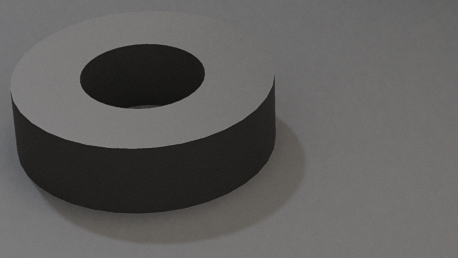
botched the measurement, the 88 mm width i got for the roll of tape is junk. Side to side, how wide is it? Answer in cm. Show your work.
Distance from the camera ~ 43.9 cm
Opposite edges: (13, 116), (275, 107)
Size in pixels = sqrt((275 - 13)**2 + (116 - 107)**2) = 262 px
Focal length ~ 1750 px
Actual size = distance from the camera * size in pixels / focal length = 43.9 * 262 / 1750 = 6.6 cm
